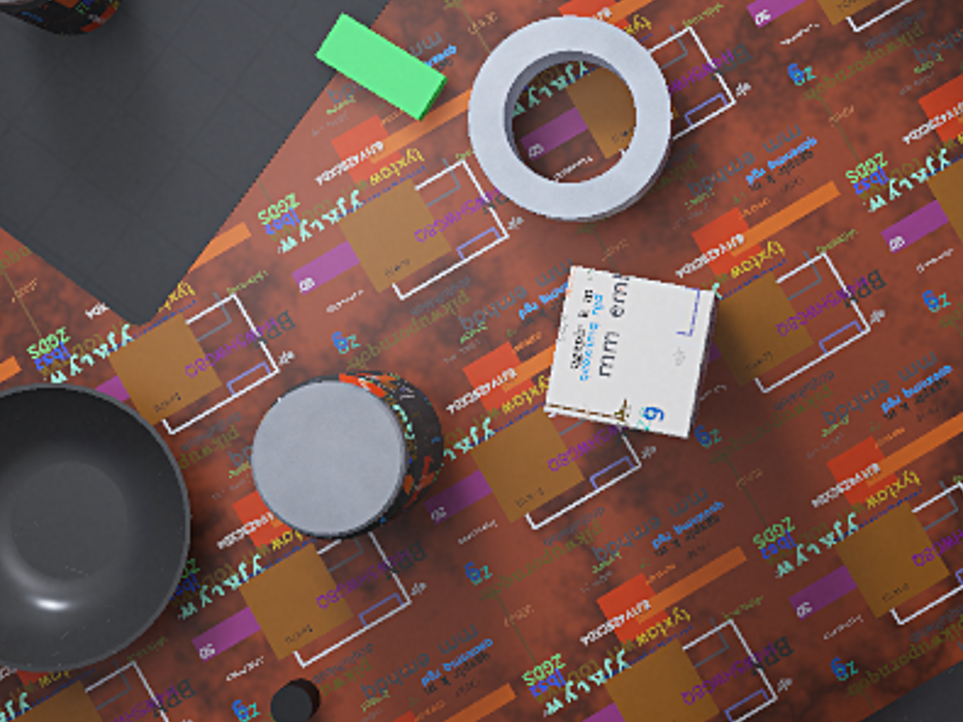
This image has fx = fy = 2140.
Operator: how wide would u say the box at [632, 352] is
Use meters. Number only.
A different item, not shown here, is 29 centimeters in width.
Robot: 0.072
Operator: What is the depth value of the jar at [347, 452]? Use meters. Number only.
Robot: 1.127
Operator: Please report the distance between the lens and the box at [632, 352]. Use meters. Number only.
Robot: 1.038
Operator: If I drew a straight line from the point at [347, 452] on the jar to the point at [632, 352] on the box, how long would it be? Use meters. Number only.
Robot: 0.187
